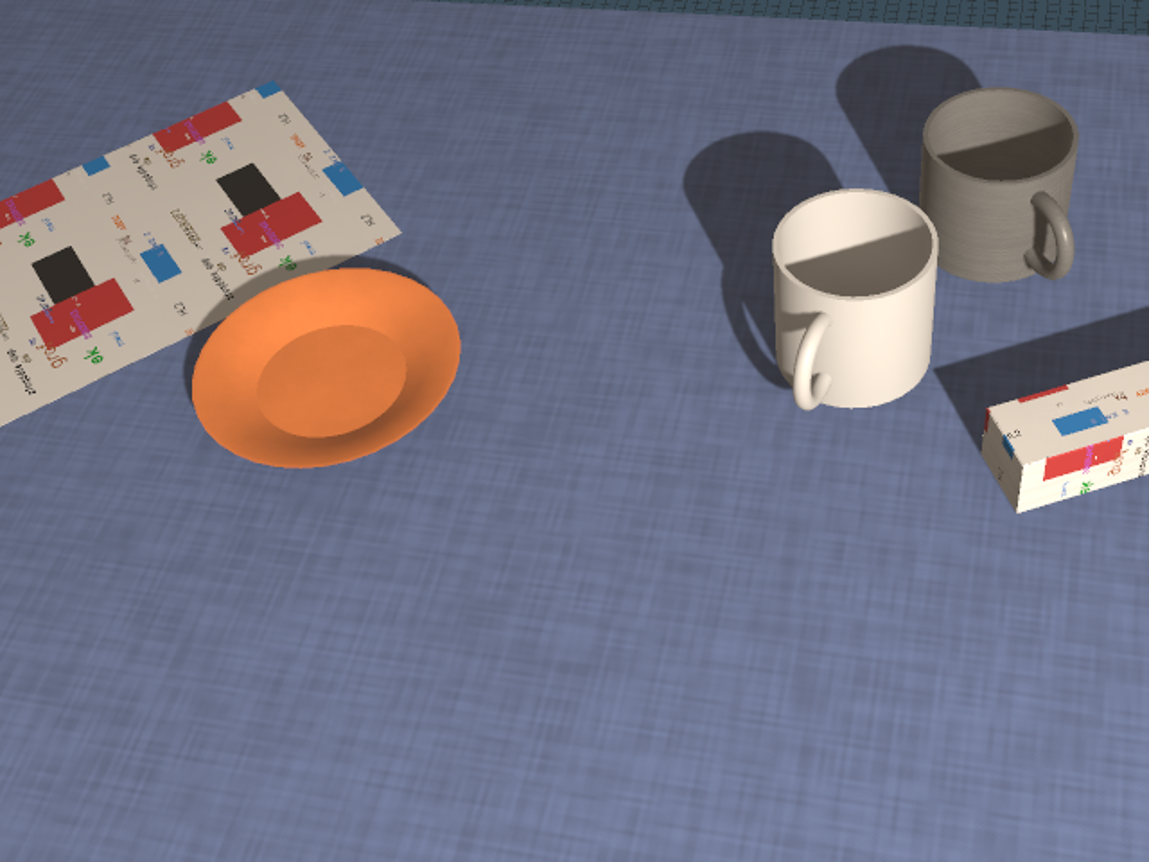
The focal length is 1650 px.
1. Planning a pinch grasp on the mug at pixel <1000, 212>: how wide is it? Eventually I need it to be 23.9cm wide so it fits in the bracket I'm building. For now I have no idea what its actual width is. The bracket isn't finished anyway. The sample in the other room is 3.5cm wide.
8.5cm
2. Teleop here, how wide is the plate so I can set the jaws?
16.2cm
